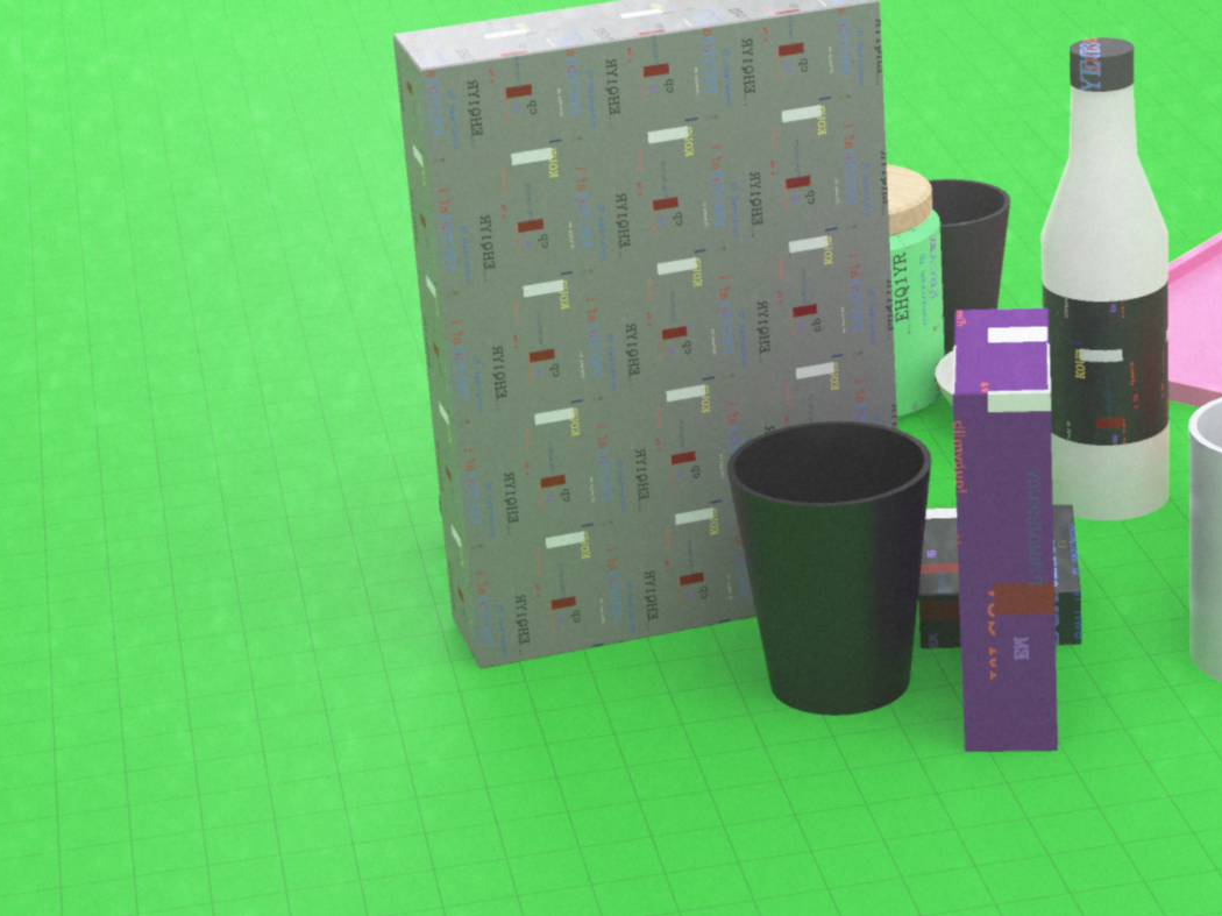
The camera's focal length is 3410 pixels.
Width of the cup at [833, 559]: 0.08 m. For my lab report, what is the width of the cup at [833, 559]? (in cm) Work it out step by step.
Real size: about 8.0 cm (as stated)
There's nothing to calculate: the width is 8.0 cm.
